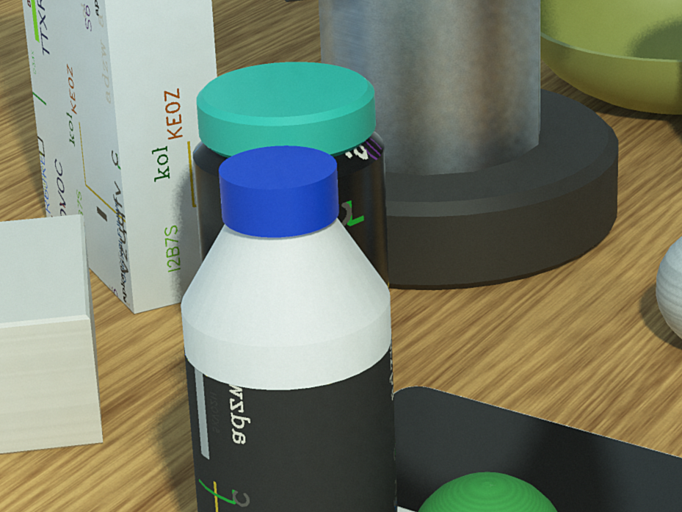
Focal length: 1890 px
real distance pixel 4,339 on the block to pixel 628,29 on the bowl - 17 in
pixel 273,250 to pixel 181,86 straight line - 8 in
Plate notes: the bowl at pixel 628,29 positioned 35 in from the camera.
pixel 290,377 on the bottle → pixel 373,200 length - 5 in
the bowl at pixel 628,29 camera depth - 35 in
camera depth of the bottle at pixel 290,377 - 18 in
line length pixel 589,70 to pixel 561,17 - 3 in
